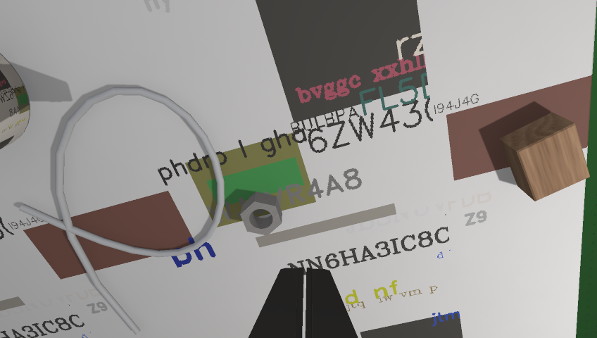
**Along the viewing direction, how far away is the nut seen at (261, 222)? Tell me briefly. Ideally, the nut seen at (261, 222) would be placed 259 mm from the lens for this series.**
264 mm from the camera.

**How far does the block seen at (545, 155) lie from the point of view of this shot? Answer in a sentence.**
Its depth is about 224 mm.

